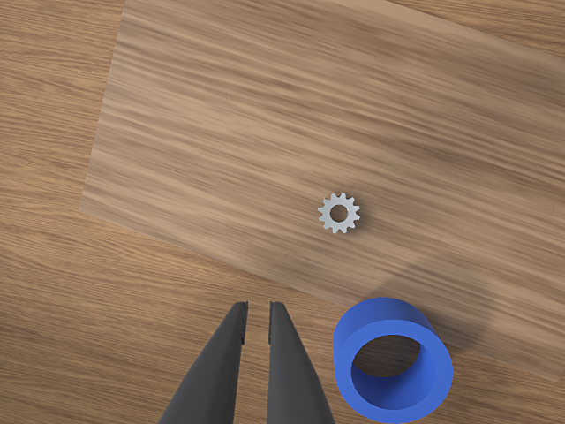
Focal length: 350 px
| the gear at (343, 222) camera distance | 340 mm |
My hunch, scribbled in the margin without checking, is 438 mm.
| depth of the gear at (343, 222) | 340 mm |
